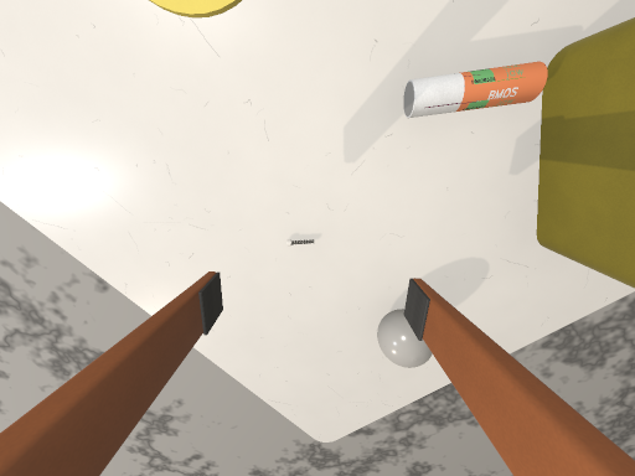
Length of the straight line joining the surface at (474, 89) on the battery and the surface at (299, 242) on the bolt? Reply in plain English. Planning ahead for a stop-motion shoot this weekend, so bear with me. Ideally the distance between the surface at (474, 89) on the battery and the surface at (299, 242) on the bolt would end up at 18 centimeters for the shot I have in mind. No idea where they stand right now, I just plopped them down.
The 3D distance between the surface at (474, 89) on the battery and the surface at (299, 242) on the bolt comes to 12.9 centimeters.
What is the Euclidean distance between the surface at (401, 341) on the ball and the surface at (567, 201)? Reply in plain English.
A straight line from the surface at (401, 341) on the ball to the surface at (567, 201) would be 12.8 centimeters long.
